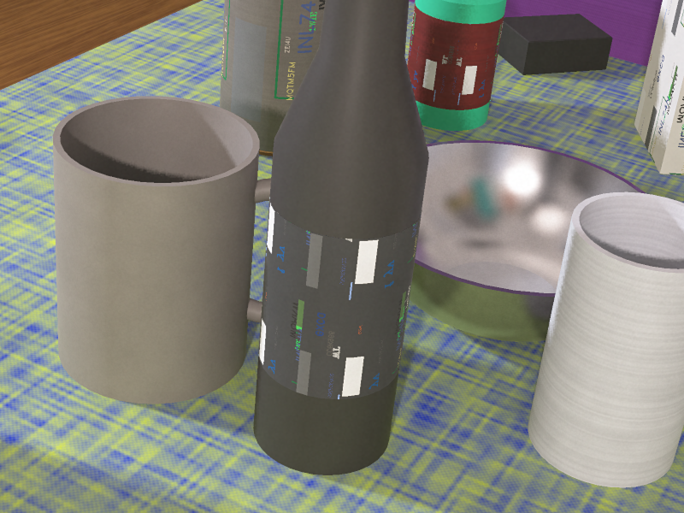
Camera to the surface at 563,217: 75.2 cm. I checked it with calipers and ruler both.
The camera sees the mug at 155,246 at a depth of 56.4 cm.
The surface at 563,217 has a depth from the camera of 75.2 cm.
